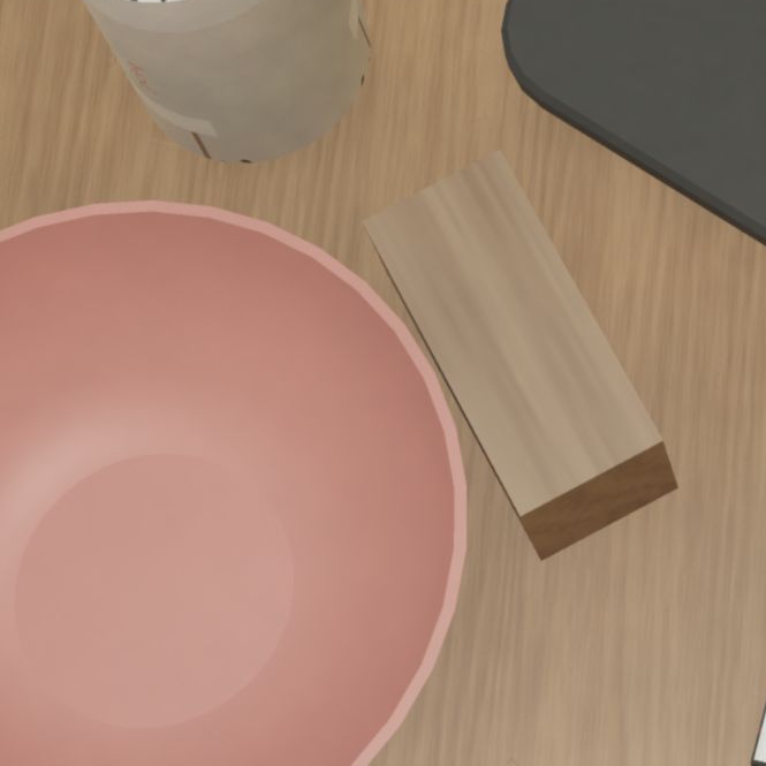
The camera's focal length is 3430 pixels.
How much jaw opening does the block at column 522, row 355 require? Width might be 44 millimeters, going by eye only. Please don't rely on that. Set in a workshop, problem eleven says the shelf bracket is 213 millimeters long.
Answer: 40 millimeters, roughly.
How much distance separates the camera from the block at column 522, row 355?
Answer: Maybe 845 millimeters.
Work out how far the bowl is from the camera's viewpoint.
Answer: Depth: 878 millimeters.
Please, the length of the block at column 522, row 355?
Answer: About 96 millimeters.
